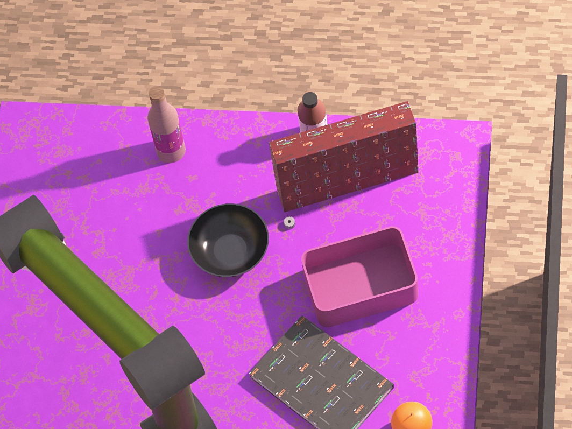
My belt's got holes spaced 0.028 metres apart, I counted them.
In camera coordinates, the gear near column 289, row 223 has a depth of 4.27 metres.
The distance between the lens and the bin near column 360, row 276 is 4.22 metres.
